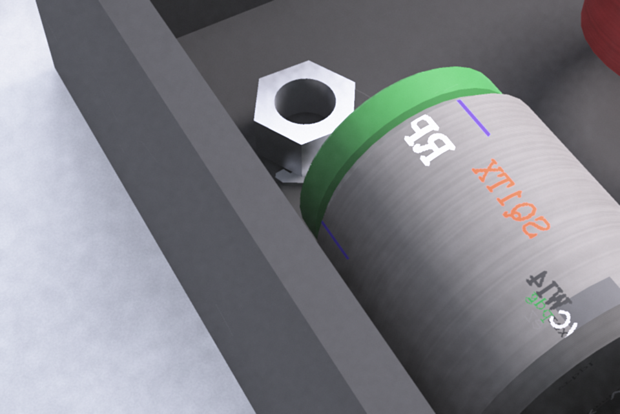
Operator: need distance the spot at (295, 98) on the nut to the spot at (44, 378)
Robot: 5.9 in
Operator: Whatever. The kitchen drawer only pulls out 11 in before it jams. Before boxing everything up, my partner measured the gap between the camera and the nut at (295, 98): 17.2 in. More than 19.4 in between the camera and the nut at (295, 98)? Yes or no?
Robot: no
